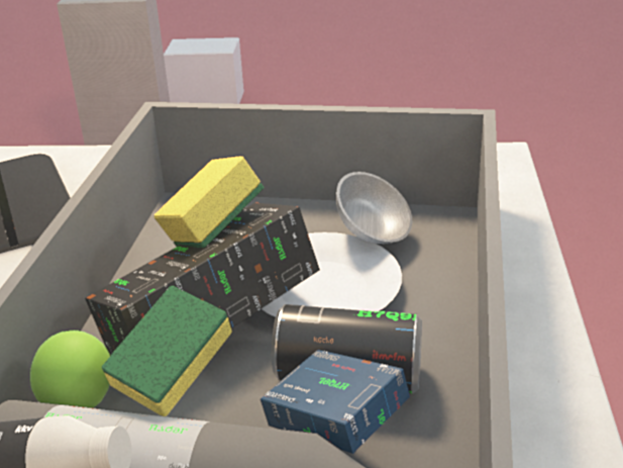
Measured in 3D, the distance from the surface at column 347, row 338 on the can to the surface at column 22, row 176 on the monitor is 572 millimetres.
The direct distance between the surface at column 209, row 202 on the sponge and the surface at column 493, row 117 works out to 333 millimetres.
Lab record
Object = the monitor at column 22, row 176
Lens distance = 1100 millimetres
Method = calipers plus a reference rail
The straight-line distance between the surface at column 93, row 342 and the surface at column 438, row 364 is 311 millimetres.
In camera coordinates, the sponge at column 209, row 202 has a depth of 781 millimetres.
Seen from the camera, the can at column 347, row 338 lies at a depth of 720 millimetres.
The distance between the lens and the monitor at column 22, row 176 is 1100 millimetres.
